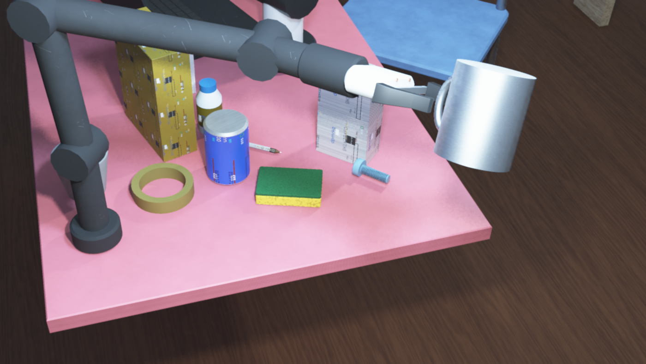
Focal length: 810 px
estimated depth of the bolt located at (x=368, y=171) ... 138.5 cm
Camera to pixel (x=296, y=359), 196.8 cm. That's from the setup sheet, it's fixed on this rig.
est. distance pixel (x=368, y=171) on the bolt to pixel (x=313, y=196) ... 12.2 cm
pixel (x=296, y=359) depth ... 196.8 cm
